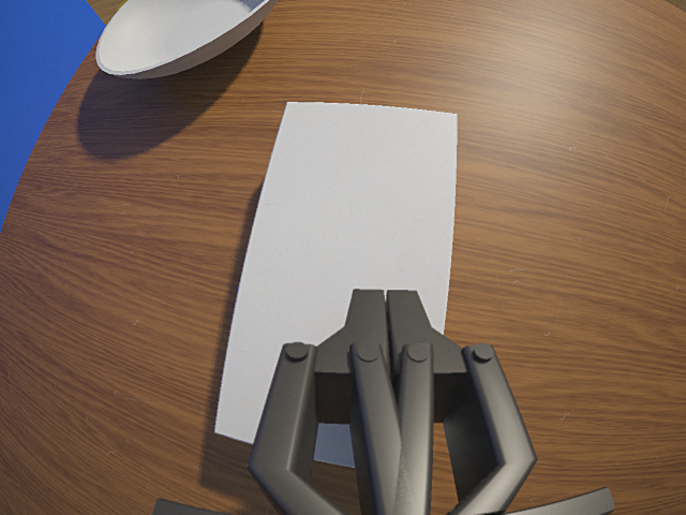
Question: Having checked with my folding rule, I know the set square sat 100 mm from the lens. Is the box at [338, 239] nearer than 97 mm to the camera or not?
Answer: no

